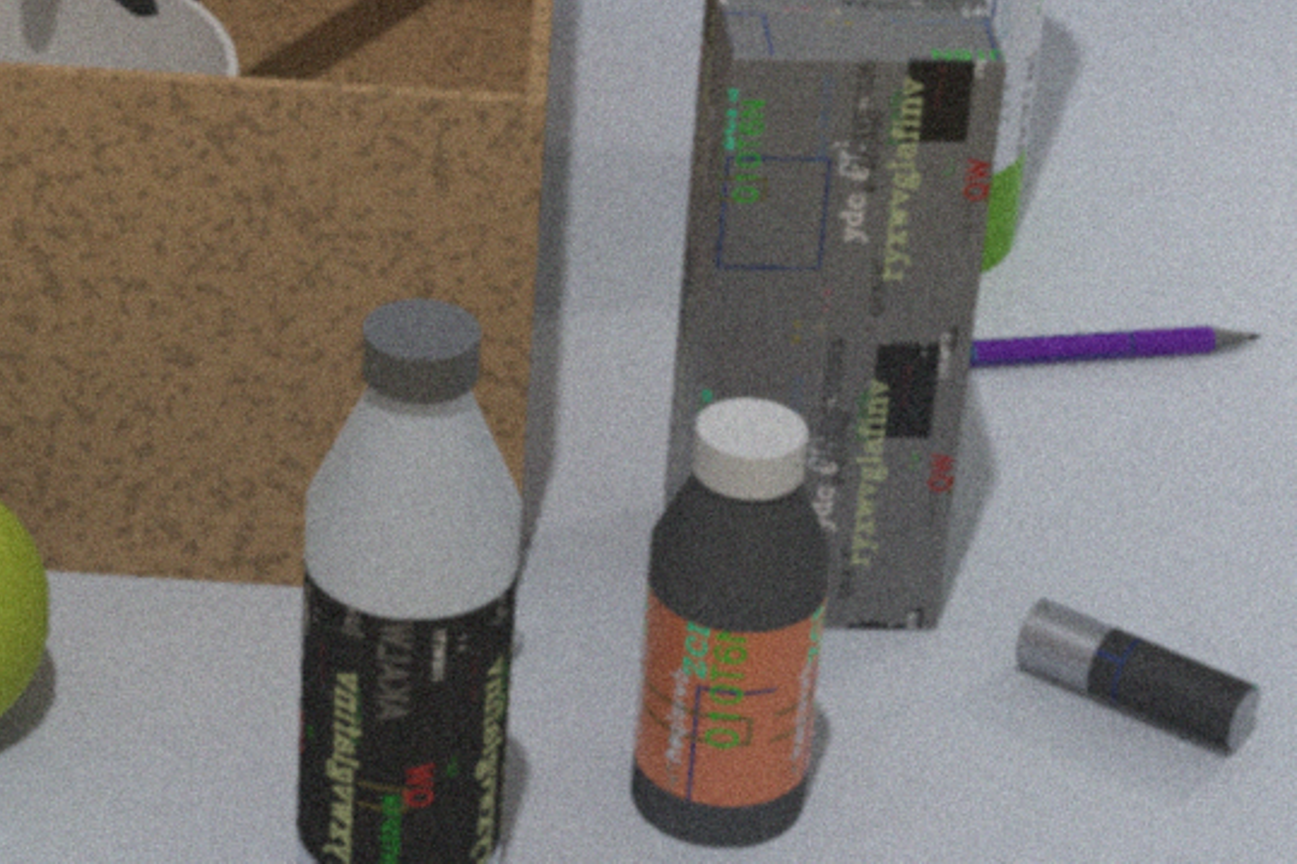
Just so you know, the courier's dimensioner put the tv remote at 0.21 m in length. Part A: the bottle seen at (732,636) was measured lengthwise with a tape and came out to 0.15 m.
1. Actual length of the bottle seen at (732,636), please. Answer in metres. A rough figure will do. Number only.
0.15
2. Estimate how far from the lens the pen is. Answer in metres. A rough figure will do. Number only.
1.6
